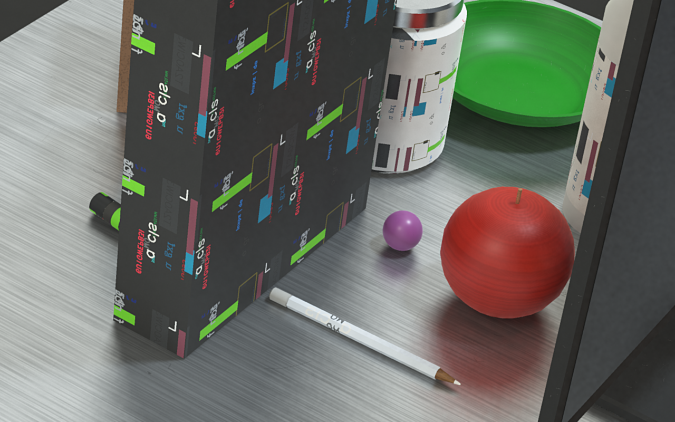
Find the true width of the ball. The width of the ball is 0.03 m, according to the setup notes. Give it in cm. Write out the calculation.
Actual size = 3.0 cm (from the question)
There's nothing to calculate: the width is 3.0 cm.
